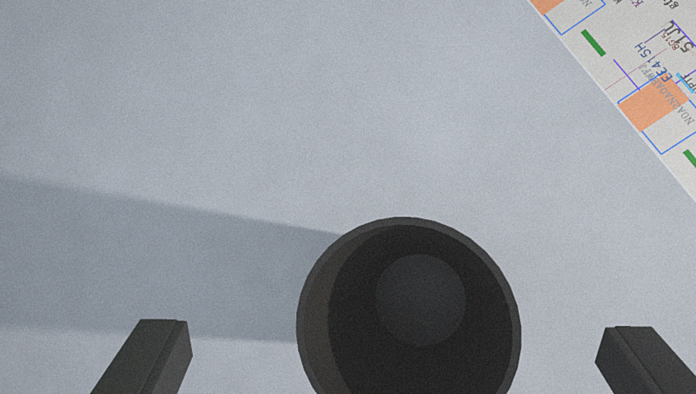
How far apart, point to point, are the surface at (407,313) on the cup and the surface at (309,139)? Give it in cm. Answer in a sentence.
Taking depth into account, the surface at (407,313) on the cup and the surface at (309,139) are 12.2 centimeters apart.
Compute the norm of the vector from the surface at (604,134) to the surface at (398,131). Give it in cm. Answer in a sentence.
Measured point to point, the surface at (604,134) and the surface at (398,131) are 11.5 centimeters apart.
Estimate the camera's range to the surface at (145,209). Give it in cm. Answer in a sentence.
The distance from the camera to the surface at (145,209) is 32 centimeters.
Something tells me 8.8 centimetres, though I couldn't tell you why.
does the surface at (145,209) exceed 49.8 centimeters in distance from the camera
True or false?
False
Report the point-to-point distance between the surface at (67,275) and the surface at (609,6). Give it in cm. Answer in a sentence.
Taking depth into account, the surface at (67,275) and the surface at (609,6) are 98.4 centimeters apart.
